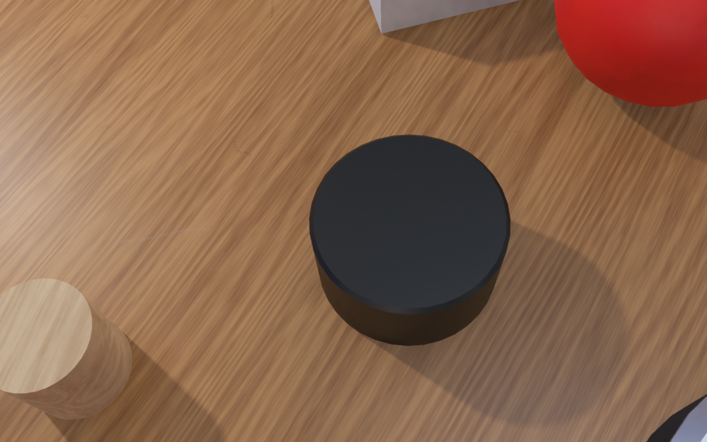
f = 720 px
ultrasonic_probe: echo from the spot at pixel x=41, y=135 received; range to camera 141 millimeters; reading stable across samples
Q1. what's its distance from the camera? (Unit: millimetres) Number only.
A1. 141

